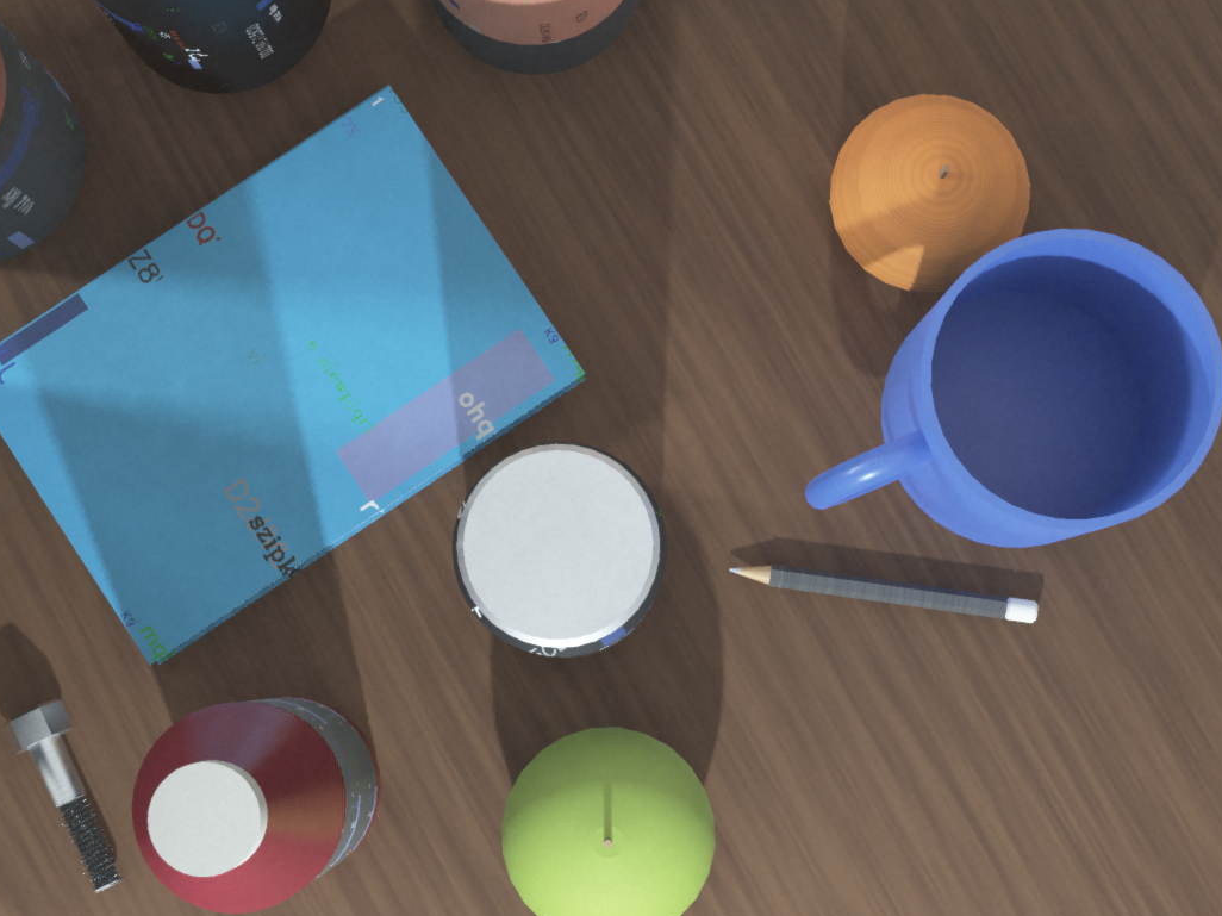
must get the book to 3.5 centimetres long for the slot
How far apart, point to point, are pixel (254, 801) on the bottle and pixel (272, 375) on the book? About 20.6 centimetres
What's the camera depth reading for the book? About 79.8 centimetres
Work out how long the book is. About 17.4 centimetres
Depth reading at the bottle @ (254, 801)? About 62.8 centimetres
